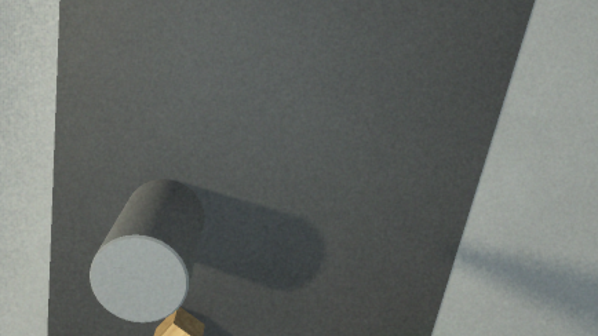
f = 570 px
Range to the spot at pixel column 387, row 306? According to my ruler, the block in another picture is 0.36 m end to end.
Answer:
0.362 m
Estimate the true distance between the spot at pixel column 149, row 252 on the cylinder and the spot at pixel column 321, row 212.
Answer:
0.117 m
